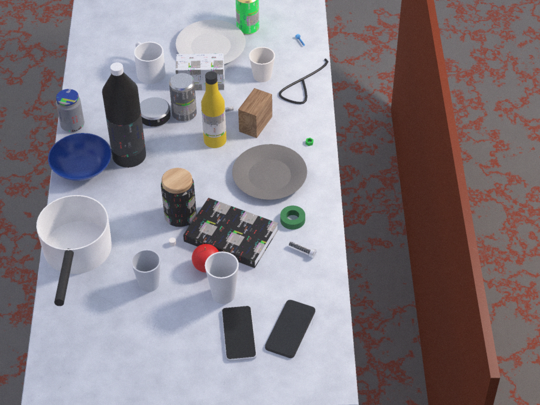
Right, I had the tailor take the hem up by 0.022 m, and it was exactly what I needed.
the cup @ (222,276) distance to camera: 2.8 m.
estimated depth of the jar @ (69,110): 3.1 m.
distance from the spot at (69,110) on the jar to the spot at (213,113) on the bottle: 0.4 m.
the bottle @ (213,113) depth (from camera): 3 m.
